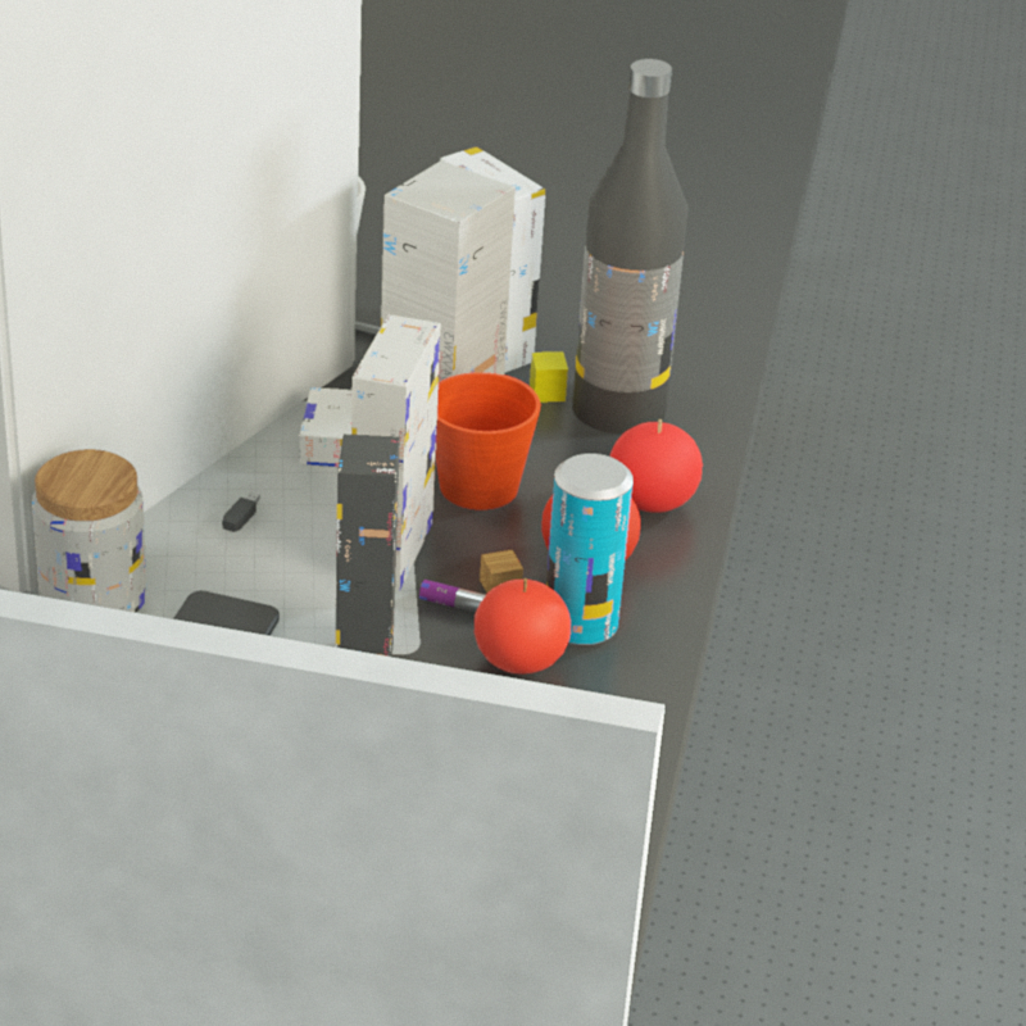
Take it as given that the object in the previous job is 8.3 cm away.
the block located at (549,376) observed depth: 193 cm
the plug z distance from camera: 180 cm
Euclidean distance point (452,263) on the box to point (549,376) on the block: 16 cm
